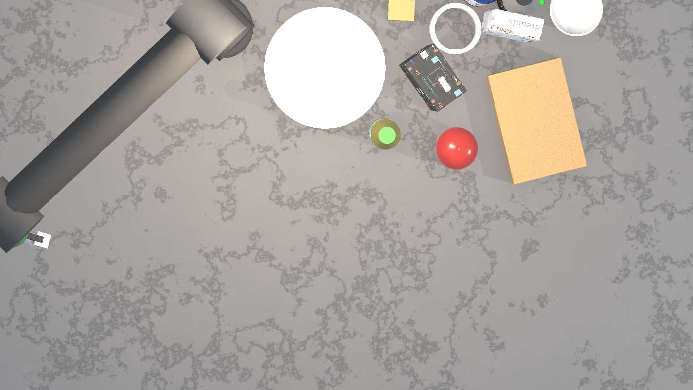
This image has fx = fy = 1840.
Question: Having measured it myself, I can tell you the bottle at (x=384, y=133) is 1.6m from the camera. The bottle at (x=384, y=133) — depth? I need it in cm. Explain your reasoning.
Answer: Depth ≈ 160.0 cm (your figure)
Answer: 160.0 cm
